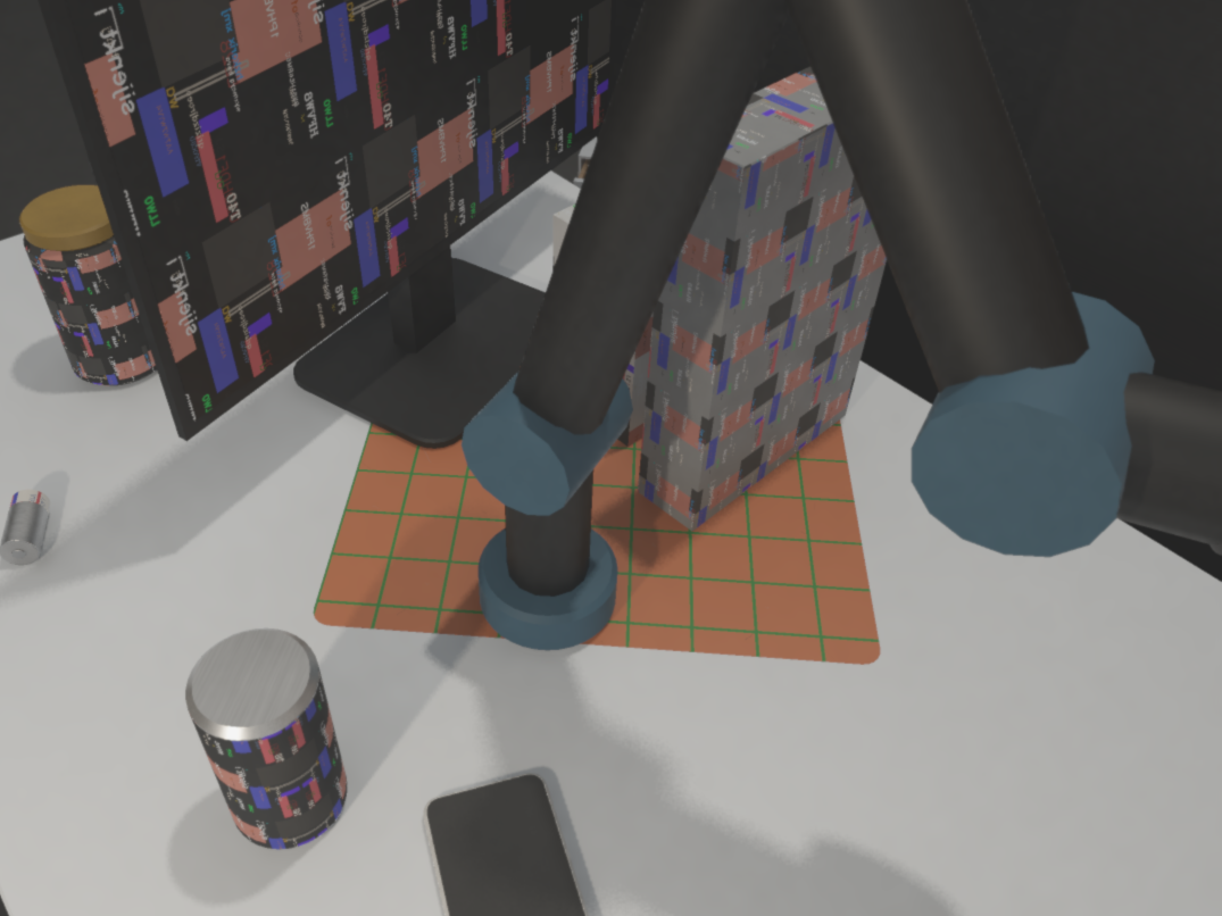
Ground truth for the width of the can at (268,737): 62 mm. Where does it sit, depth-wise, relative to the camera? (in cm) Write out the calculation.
True size = 6.2 cm (from the question)
Endpoints: (207, 754), (331, 723)
Apparent size = √((331 - 207)² + (754 - 723)²) = 128 px
Focal length ≈ 1060 px
Distance from the camera = focal length × true size / apparent size = 1060 × 6.2 / 128 = 51.3 cm
